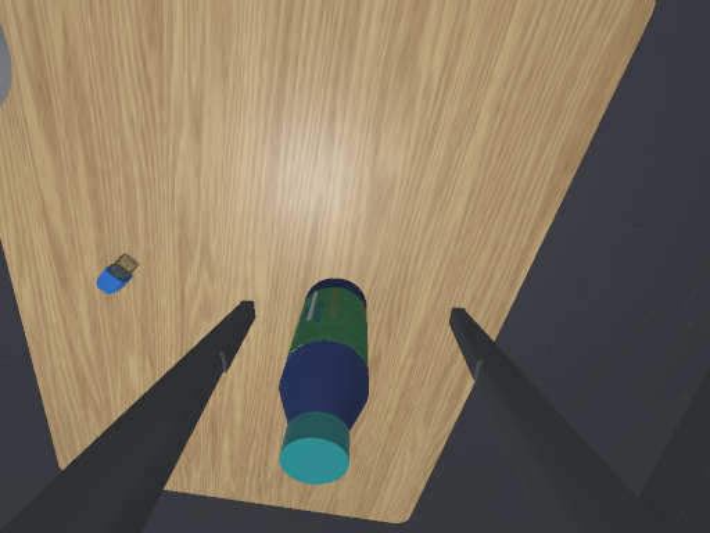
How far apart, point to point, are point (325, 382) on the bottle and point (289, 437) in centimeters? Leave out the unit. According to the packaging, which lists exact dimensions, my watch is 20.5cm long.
2.8

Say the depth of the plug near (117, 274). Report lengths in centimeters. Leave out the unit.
23.2

